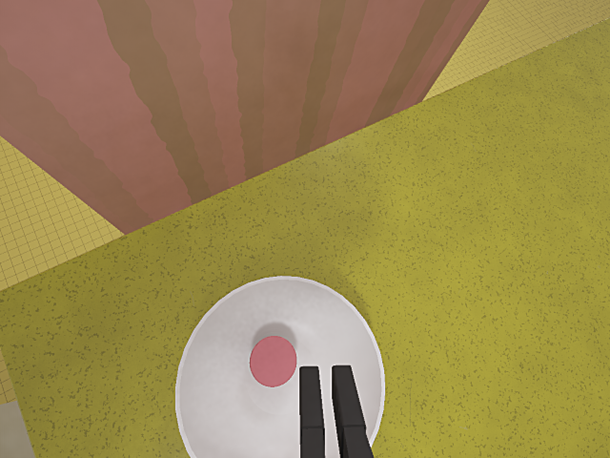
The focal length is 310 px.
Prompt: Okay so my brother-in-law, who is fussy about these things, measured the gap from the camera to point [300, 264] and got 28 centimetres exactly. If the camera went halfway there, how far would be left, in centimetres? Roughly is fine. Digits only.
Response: 14

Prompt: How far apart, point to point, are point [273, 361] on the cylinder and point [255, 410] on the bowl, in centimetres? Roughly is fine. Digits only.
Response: 4

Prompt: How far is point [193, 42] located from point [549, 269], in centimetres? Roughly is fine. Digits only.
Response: 53

